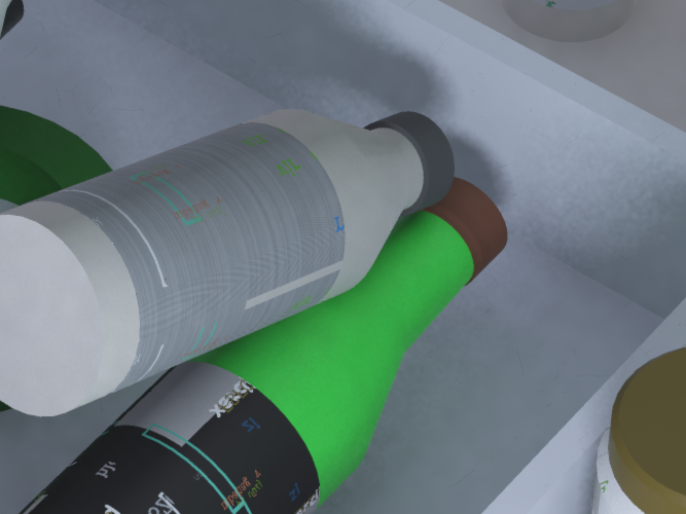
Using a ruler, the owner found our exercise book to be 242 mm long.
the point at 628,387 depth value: 1172 mm
